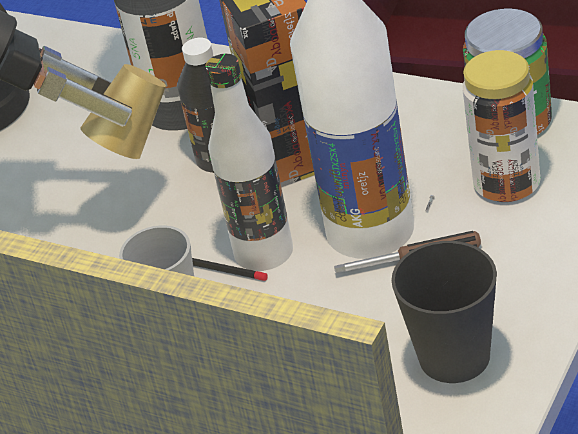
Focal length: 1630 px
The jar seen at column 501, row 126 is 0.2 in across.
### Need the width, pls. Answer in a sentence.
About 0.2 ft, going by the photo. Is 0.2 in a typo?

